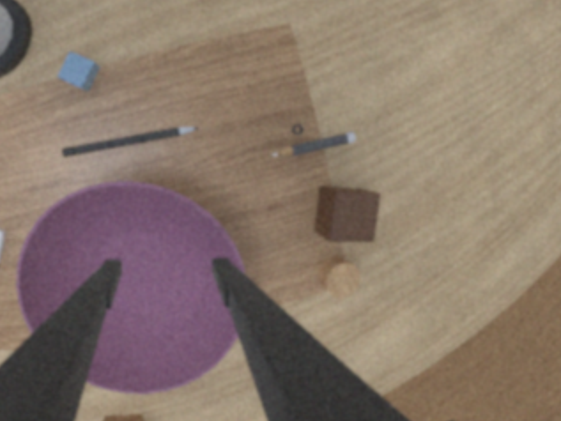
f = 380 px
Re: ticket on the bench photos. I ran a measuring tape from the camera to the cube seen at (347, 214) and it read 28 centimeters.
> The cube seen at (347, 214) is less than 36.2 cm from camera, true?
yes
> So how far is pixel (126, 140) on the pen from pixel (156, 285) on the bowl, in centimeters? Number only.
11.7
